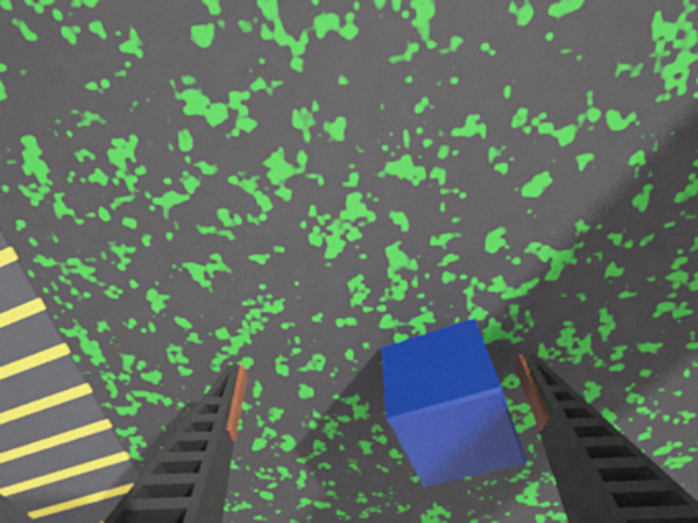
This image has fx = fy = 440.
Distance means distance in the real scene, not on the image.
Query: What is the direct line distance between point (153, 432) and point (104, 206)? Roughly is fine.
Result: About 11cm
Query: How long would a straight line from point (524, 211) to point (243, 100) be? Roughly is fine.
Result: About 10cm
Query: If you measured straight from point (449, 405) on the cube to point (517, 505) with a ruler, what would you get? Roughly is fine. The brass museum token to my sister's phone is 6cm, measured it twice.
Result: About 13cm
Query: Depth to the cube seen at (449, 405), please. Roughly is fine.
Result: About 14cm
